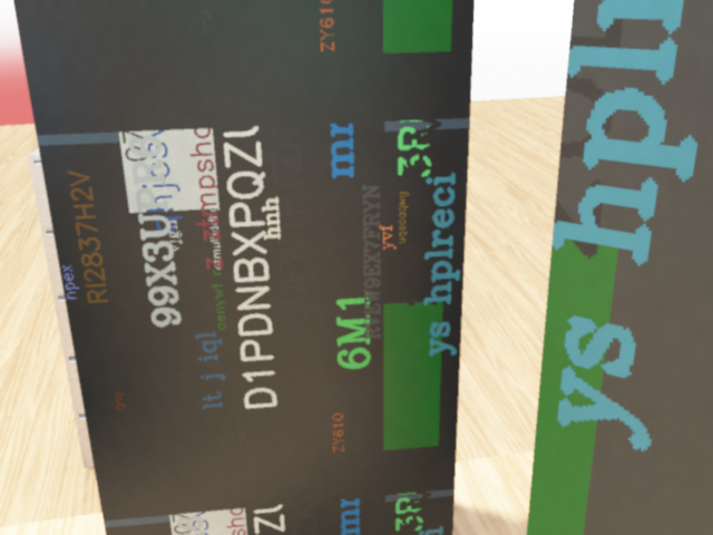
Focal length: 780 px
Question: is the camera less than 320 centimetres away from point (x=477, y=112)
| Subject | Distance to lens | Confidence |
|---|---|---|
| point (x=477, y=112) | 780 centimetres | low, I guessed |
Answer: no

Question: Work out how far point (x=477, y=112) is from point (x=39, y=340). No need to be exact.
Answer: About 308 centimetres apart.

